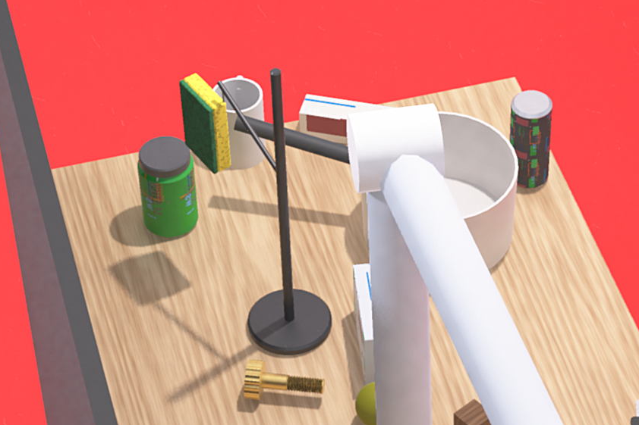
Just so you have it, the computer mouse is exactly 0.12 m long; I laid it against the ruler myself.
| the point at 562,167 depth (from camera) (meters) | 4 |
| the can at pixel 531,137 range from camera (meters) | 3.1 |
